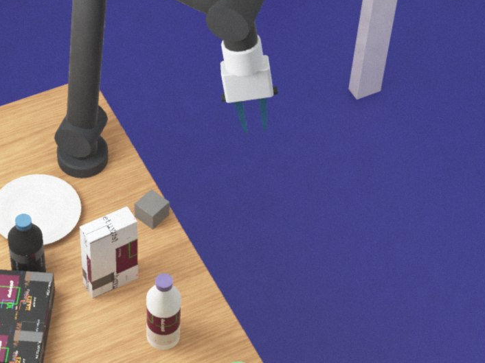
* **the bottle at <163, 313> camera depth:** 239 centimetres.
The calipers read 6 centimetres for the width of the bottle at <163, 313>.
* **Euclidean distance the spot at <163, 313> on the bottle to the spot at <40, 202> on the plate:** 42 centimetres.
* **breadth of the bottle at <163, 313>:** 6 centimetres.
